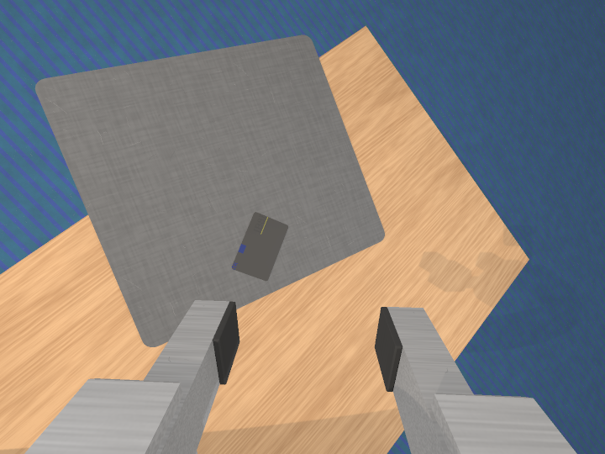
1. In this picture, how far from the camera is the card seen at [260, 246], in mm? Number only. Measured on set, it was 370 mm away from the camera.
370
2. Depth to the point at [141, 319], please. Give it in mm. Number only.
324
